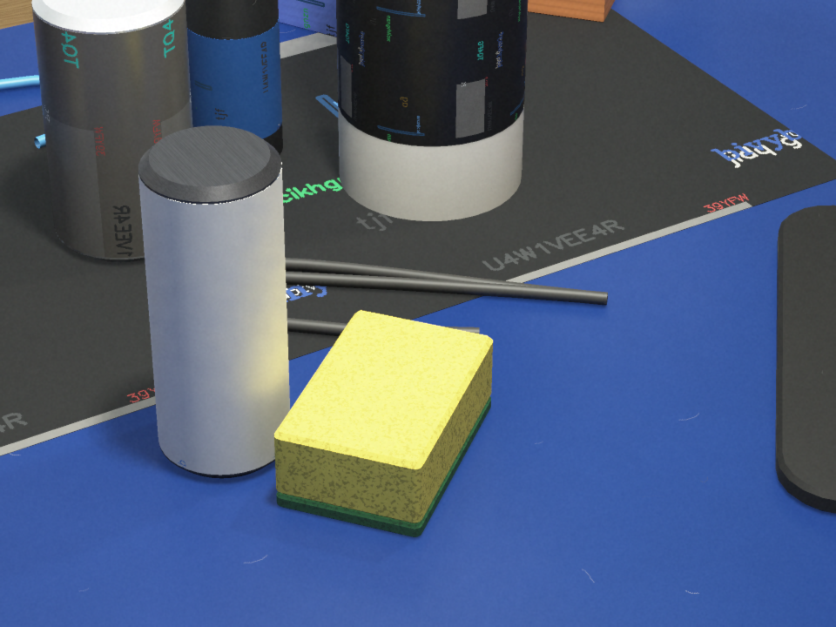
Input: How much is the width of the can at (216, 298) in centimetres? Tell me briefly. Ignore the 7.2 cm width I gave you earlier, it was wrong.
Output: Width-wise, the can at (216, 298) comes in at 5.2 centimetres.
